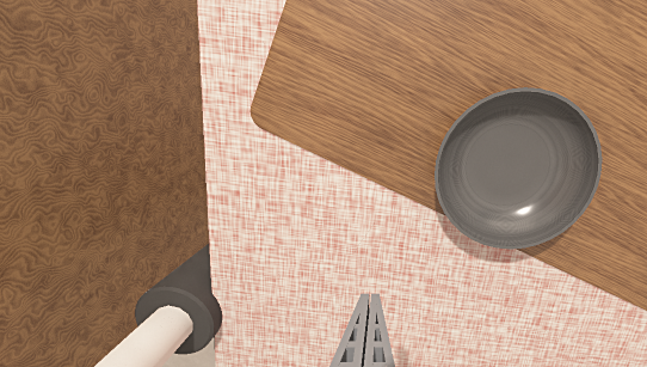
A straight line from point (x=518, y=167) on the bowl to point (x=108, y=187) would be 551 mm long.
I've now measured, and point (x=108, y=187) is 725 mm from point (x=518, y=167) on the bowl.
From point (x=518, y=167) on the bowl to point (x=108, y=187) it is 725 mm.
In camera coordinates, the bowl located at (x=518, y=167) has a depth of 424 mm.
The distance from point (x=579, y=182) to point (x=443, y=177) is 165 mm.
